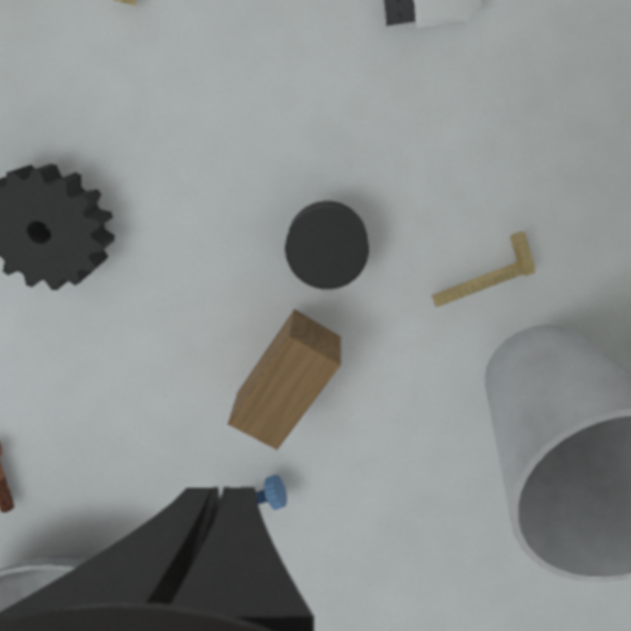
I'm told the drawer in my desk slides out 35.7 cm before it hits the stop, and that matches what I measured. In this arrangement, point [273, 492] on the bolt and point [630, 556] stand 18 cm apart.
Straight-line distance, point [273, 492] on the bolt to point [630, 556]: 18 cm.
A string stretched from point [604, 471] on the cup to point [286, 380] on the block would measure 16 cm.
